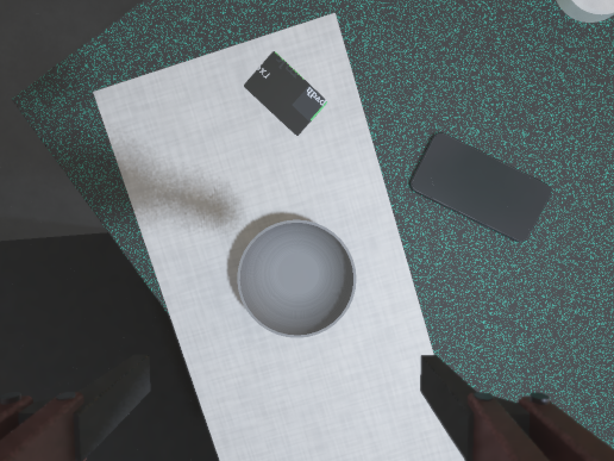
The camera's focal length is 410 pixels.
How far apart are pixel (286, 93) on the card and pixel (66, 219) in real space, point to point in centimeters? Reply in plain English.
The 3D distance between pixel (286, 93) on the card and pixel (66, 219) comes to 126.6 cm.
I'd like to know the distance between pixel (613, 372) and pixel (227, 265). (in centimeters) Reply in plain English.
A straight line from pixel (613, 372) to pixel (227, 265) would be 49.3 cm long.
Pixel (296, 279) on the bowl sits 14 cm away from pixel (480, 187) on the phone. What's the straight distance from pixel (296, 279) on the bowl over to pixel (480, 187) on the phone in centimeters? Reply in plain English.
A string stretched from pixel (296, 279) on the bowl to pixel (480, 187) on the phone would measure 14 cm.
